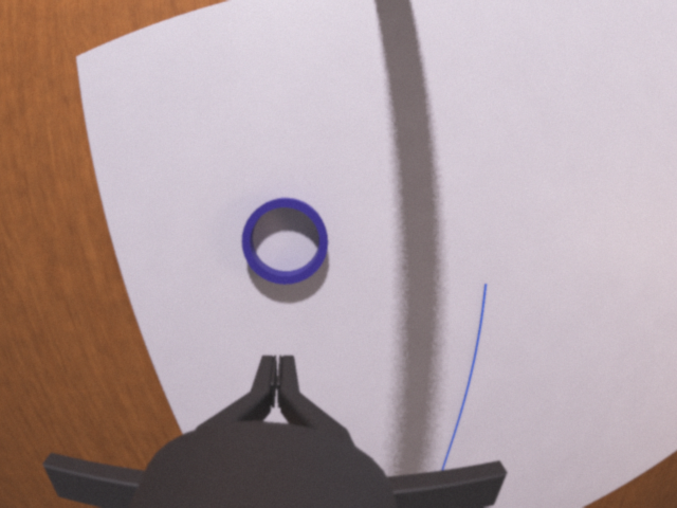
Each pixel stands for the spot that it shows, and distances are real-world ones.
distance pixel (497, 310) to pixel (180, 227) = 0.41 m.
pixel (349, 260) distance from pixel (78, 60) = 0.43 m.
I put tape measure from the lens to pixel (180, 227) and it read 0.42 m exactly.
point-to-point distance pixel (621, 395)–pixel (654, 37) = 0.61 m.
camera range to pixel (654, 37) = 0.41 m.
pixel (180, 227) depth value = 0.42 m.
